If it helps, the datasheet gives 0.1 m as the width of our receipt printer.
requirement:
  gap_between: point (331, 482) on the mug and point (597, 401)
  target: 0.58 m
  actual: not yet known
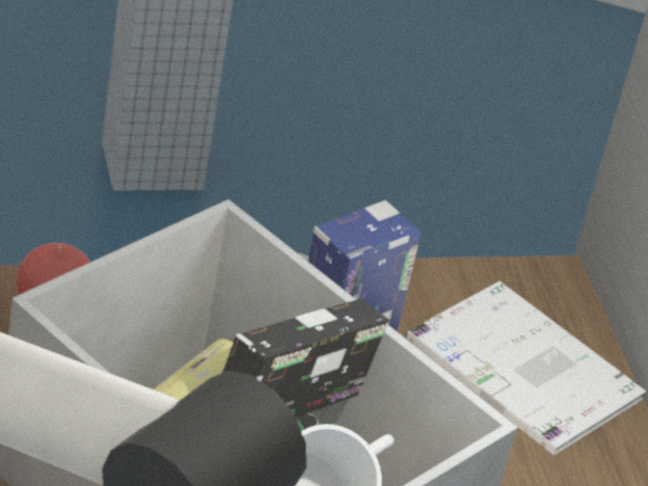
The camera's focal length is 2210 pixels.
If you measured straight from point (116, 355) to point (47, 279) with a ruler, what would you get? Approx. 0.16 m.
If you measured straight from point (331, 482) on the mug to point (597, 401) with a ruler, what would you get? Approx. 0.46 m.
